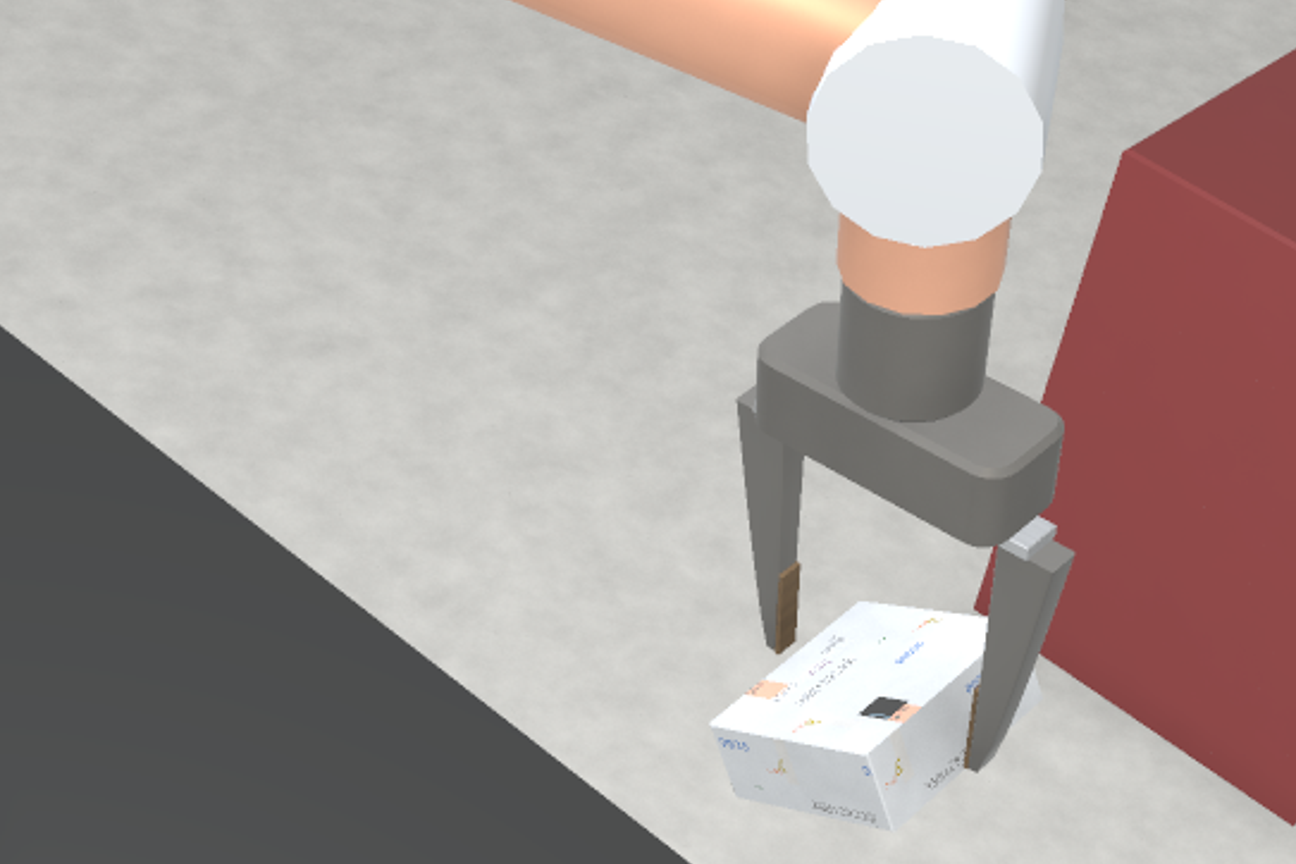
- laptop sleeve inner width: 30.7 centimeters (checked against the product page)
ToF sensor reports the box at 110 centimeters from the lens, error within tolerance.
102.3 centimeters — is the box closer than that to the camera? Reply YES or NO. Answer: NO
